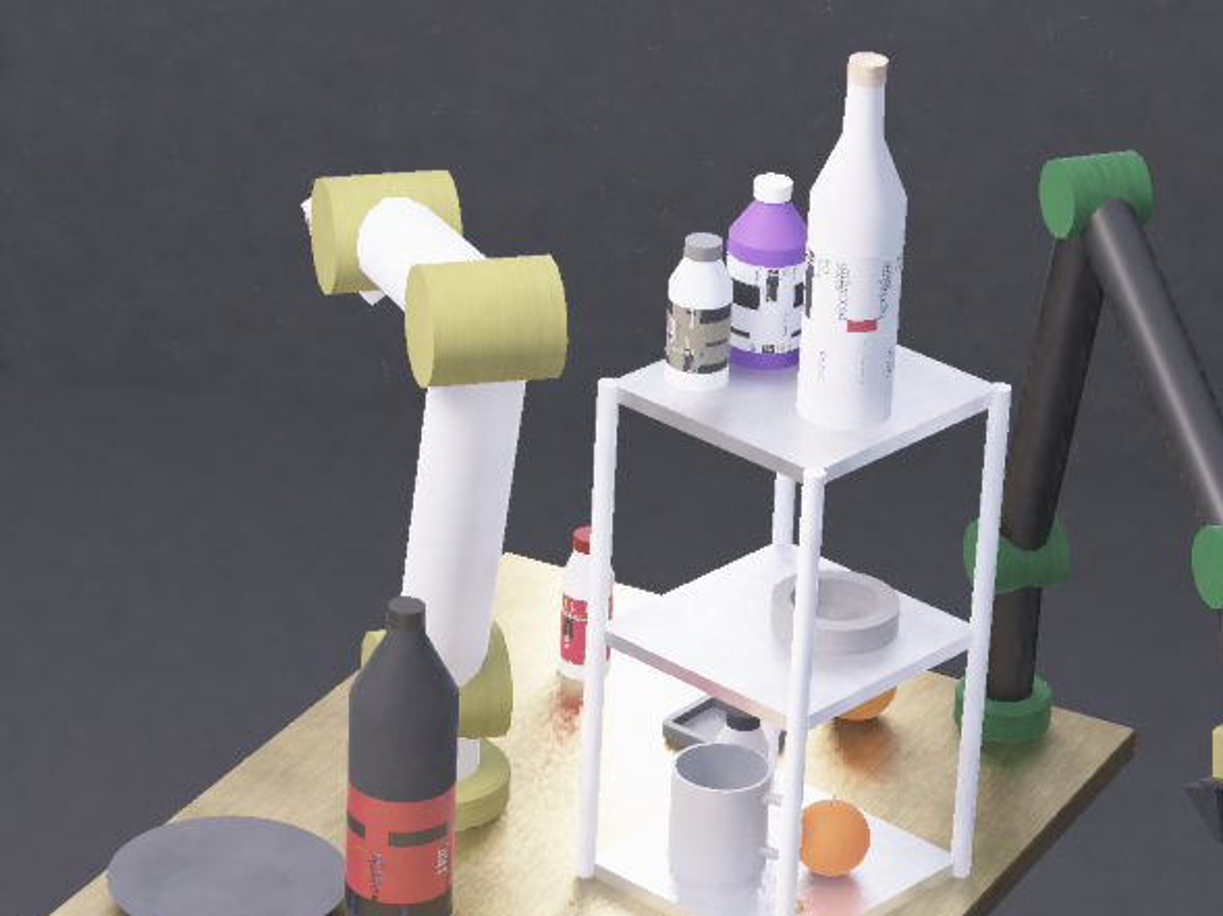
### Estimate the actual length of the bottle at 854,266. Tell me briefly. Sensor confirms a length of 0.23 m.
0.23 m.

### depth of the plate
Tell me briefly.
That's 3.14 m.

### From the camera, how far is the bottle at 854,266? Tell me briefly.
It's 2.94 m away.

